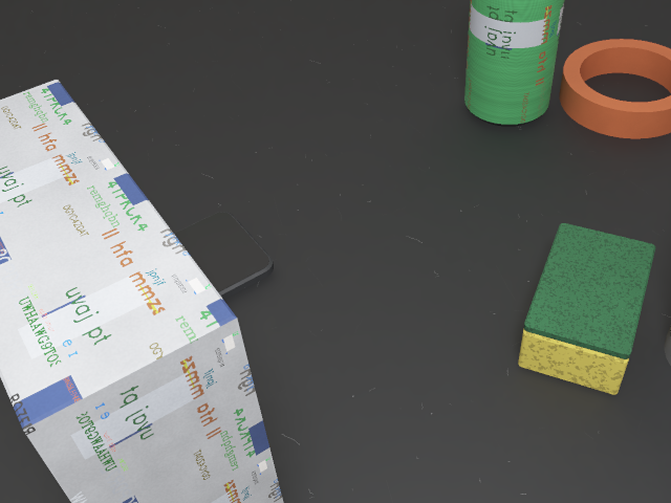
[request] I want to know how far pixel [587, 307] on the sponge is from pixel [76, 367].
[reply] Roughly 297 millimetres.
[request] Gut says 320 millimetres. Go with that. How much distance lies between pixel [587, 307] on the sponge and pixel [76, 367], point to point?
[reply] Roughly 297 millimetres.
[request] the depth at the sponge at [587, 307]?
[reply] Roughly 423 millimetres.
